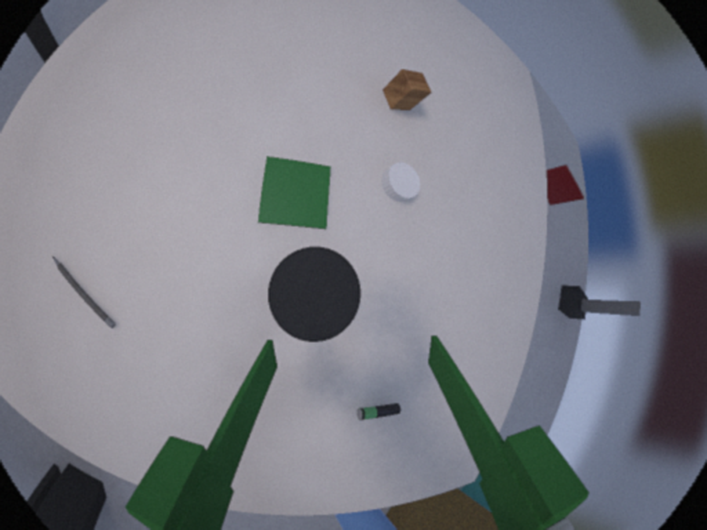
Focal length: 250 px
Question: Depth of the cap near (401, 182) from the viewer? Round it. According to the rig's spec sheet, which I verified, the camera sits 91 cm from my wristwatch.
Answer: 25 cm

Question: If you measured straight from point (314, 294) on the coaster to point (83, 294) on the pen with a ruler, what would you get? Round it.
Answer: 23 cm

